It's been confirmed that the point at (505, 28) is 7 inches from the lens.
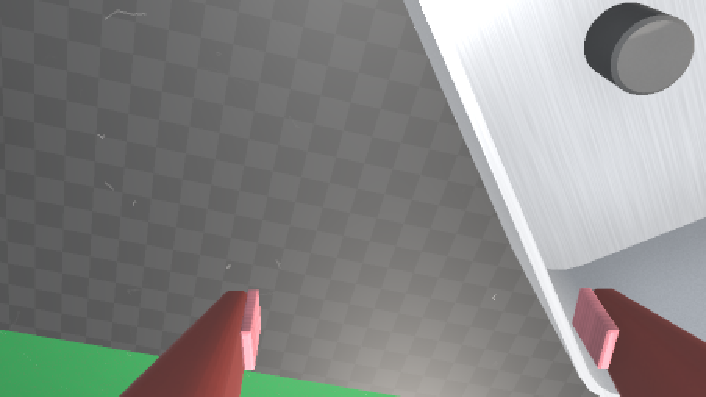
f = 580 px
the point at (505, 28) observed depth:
7 inches.
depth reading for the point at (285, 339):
9 inches.
